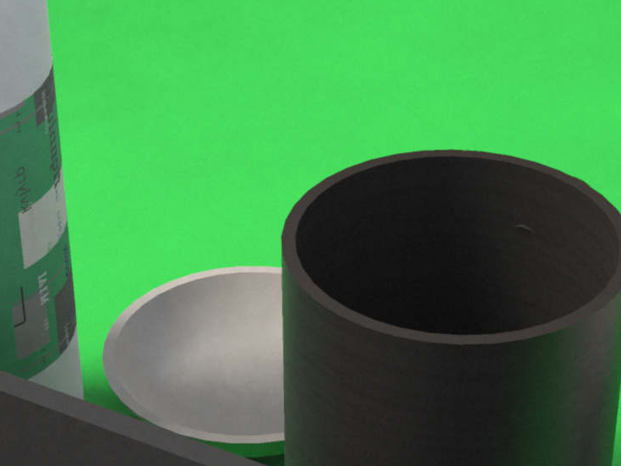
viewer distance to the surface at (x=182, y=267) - 56.8 cm
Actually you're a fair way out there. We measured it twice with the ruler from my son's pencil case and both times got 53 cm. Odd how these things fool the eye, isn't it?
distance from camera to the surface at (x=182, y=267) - 53 cm
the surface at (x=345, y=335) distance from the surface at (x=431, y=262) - 6.5 cm
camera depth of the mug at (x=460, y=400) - 34.9 cm
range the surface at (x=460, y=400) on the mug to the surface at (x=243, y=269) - 15.7 cm
